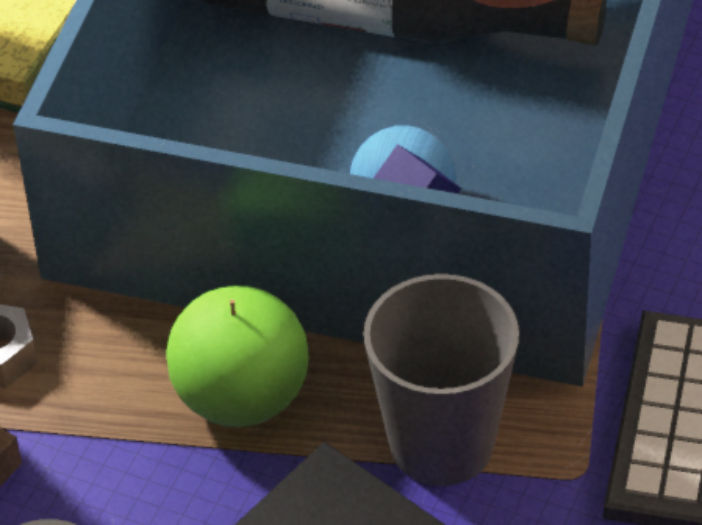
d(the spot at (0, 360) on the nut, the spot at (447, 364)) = 0.23m
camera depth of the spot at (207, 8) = 1.58m
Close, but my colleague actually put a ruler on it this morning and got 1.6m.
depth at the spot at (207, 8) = 1.6m
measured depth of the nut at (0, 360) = 1.4m
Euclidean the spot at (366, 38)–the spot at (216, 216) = 0.24m
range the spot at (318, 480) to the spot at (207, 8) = 0.38m
